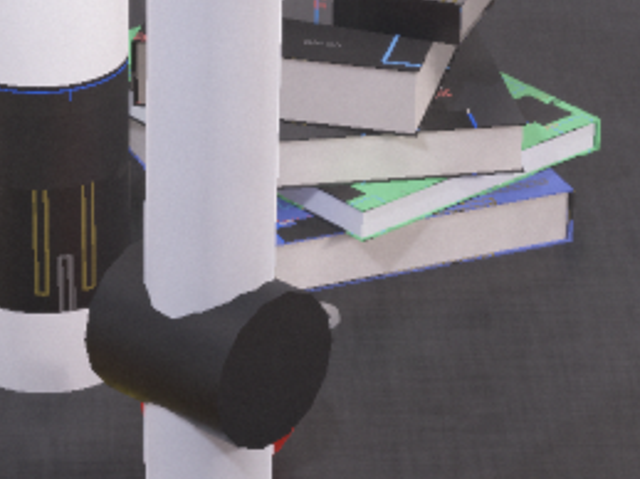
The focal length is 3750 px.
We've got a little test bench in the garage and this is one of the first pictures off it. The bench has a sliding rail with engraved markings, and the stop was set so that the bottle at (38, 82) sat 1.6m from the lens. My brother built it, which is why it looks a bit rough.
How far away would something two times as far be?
3.2m

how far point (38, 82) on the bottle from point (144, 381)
0.29m

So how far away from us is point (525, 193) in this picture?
1.79m

